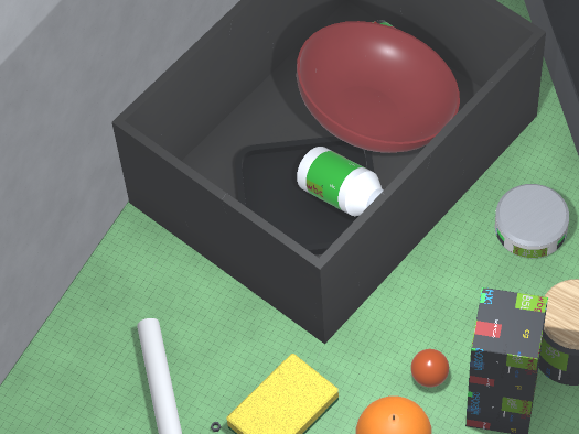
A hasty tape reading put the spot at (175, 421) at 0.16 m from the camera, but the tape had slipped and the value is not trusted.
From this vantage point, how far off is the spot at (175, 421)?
2.2 m
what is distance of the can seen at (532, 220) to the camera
2.3 m
